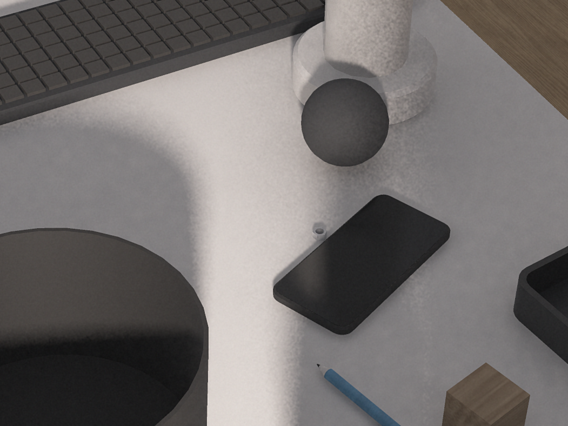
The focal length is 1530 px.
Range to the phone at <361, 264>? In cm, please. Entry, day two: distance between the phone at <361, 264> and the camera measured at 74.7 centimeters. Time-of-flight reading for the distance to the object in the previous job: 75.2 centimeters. 74.7 centimeters
